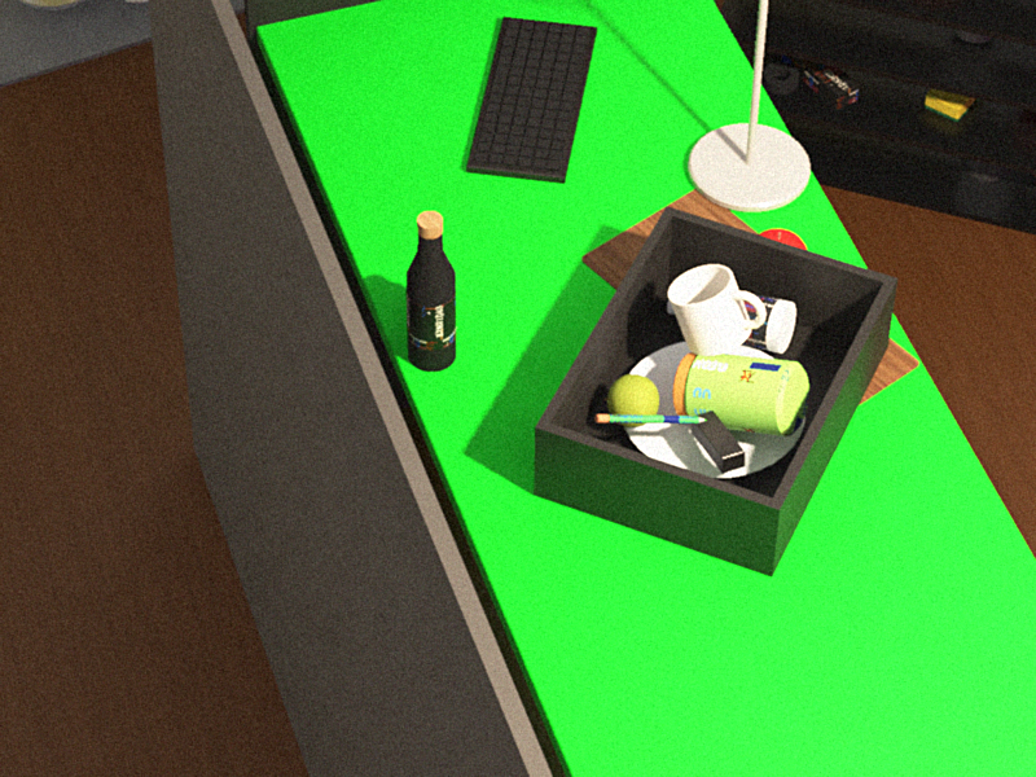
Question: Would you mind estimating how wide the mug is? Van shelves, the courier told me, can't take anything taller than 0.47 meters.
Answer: 0.09 meters

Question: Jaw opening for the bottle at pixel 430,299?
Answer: 0.06 meters

